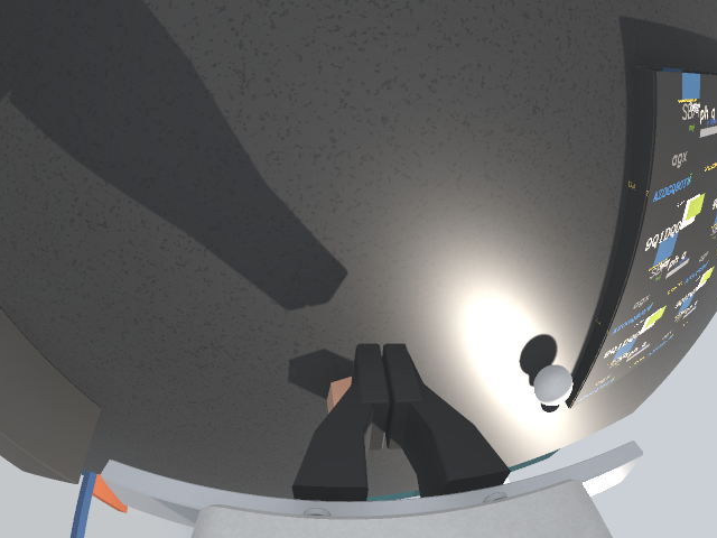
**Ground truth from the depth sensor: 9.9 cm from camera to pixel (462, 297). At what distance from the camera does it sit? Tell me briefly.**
The camera is separated from pixel (462, 297) by 9.9 cm.

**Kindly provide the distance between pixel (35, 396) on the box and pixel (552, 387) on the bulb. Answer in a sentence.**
The direct distance between pixel (35, 396) on the box and pixel (552, 387) on the bulb works out to 23.7 cm.

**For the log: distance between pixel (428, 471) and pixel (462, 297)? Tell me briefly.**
Straight-line distance, pixel (428, 471) to pixel (462, 297): 5.8 cm.

